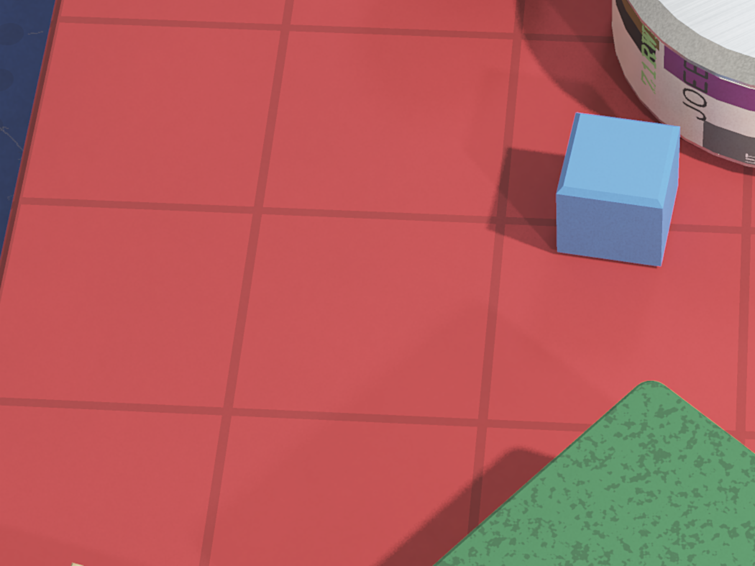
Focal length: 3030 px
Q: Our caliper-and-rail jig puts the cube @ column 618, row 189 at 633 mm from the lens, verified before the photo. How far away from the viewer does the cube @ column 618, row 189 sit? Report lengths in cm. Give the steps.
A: Distance from the camera = 63.3 cm (given)
No estimate is needed, so the answer is 63.3 cm.
